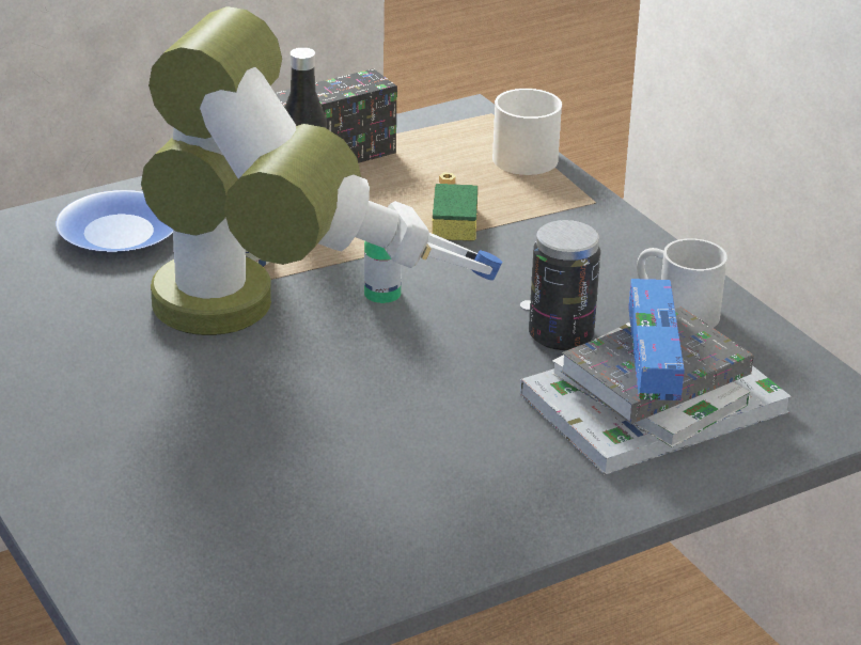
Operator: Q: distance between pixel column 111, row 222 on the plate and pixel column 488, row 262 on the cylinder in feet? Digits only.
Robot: 1.9
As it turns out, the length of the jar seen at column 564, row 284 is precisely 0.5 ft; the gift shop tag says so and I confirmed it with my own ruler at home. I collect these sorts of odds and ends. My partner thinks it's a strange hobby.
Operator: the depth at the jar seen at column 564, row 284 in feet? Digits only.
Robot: 7.5
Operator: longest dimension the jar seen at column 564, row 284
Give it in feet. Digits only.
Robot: 0.5
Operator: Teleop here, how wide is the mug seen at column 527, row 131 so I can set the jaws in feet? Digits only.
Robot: 0.3
